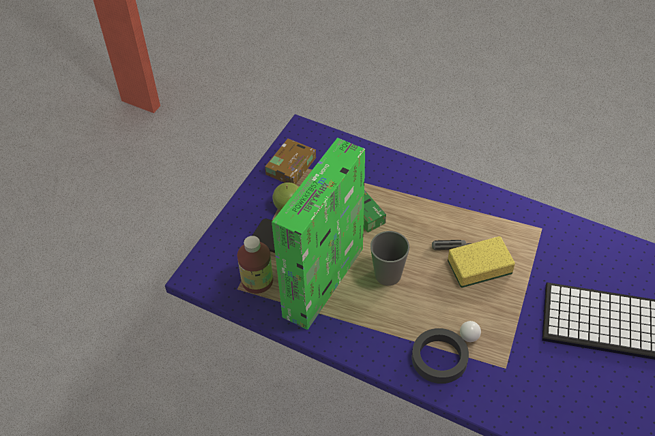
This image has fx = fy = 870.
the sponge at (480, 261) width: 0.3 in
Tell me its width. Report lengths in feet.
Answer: I think there's been a mix-up: it looks like 0.3 ft, not 0.3 in.
